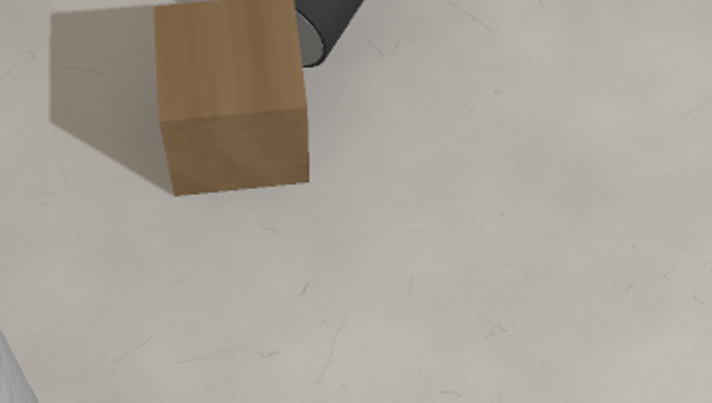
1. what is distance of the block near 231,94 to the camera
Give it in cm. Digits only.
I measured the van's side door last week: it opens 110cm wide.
28
